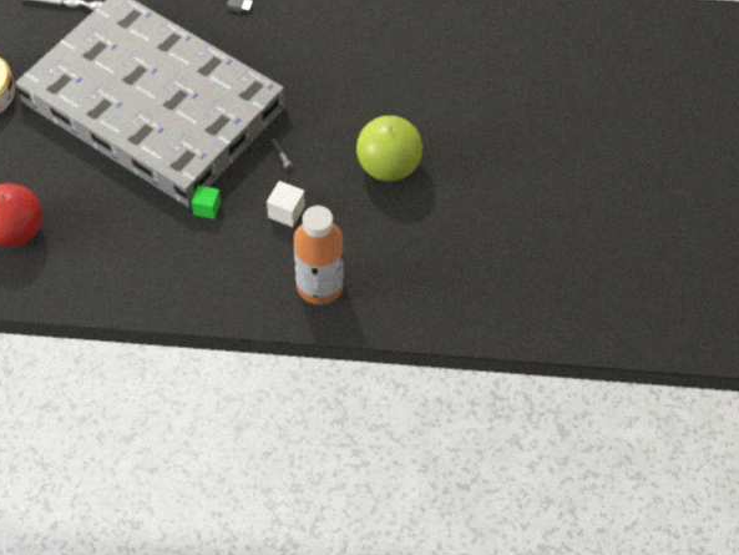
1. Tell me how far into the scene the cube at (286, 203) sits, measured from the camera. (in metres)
About 1.55 m
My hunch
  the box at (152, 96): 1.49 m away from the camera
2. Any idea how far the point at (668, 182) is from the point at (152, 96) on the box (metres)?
About 0.61 m
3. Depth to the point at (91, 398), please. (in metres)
About 2.34 m
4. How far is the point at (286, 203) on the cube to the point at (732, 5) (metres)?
About 0.64 m
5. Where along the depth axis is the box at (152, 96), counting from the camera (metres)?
About 1.62 m
